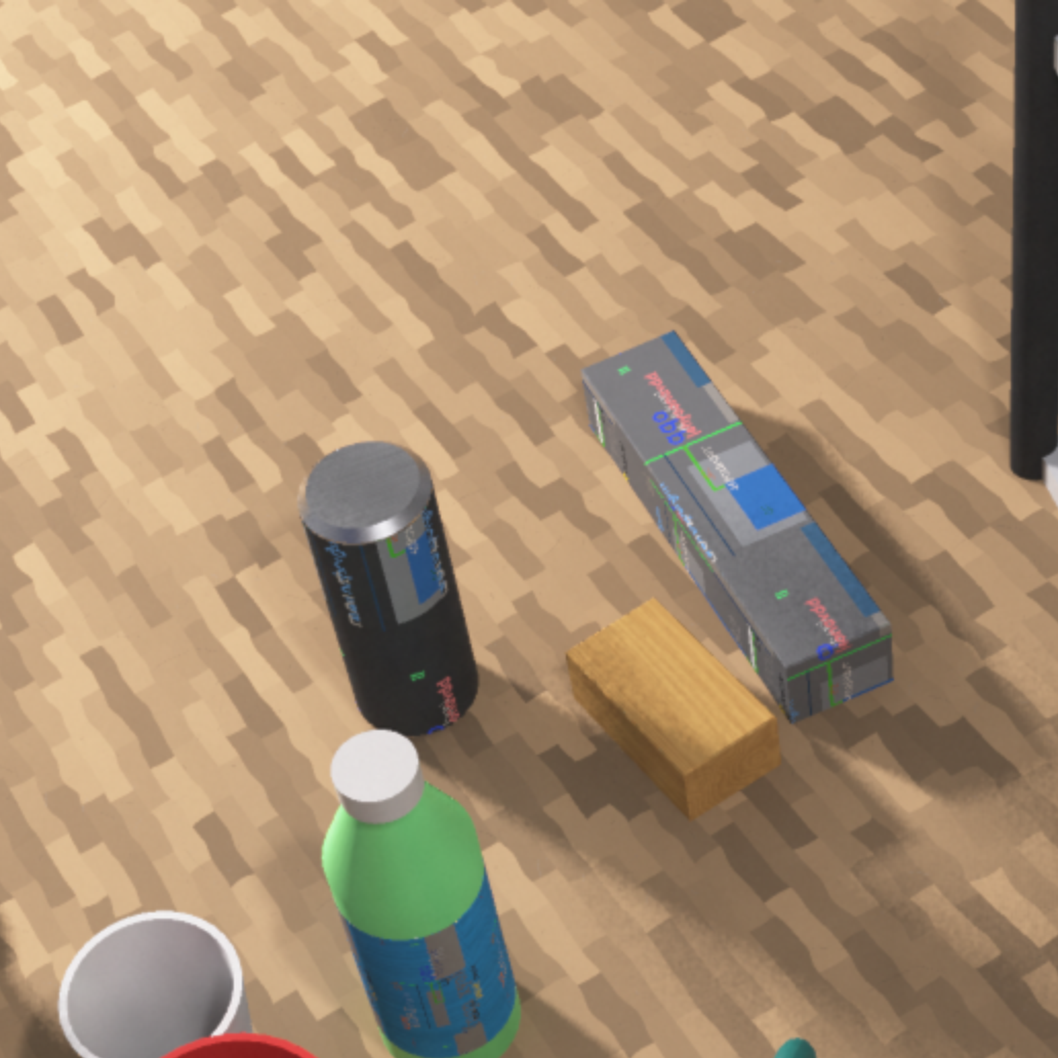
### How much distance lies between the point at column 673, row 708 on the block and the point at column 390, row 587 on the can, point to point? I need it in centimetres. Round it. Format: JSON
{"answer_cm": 12}

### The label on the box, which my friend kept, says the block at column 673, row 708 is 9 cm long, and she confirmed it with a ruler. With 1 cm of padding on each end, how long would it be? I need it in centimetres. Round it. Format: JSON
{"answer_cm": 11}

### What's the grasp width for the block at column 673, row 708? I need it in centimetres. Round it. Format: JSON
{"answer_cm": 5}

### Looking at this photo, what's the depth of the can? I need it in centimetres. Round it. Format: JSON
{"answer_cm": 106}

